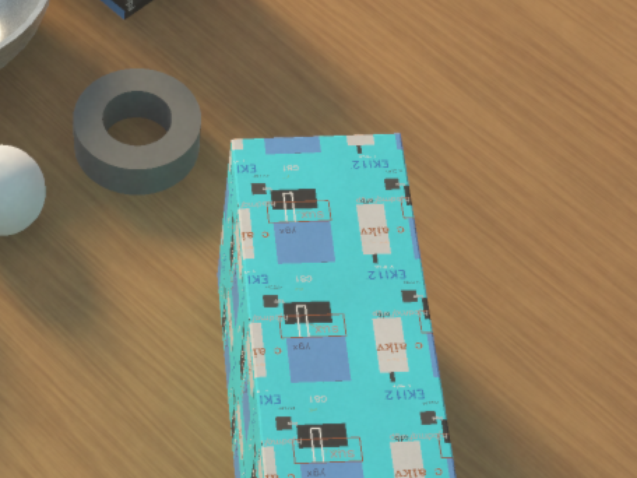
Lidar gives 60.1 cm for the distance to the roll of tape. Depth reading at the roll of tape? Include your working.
Depth ≈ 60.1 cm, as given
No estimate is needed, so the answer is 60.1 cm.
